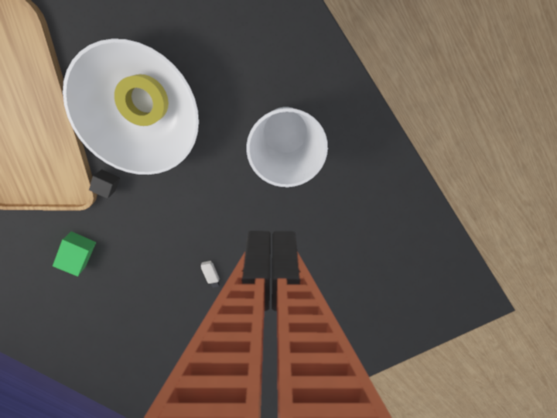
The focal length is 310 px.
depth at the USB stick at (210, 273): 51.4 cm
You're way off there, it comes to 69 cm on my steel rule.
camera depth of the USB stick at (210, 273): 69 cm
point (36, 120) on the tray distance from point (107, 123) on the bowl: 12.5 cm
